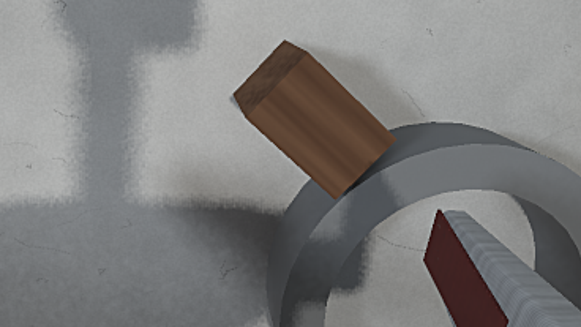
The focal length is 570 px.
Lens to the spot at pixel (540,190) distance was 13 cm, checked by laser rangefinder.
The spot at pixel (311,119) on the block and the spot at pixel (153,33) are 4 cm apart.
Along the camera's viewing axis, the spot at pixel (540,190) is 13 cm out.
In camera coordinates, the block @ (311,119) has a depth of 11 cm.
